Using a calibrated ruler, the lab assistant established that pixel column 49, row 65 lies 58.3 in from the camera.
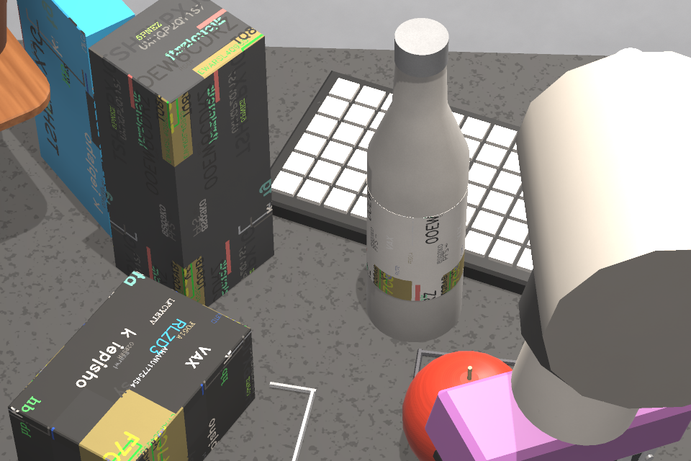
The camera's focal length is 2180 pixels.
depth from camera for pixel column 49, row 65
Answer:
58.3 in
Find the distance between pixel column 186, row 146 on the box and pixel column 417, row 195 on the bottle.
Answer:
5.8 in
